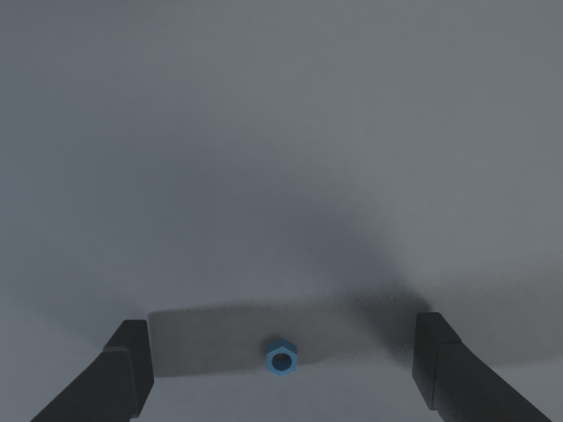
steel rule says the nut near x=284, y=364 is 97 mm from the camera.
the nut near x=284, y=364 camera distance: 97 mm.
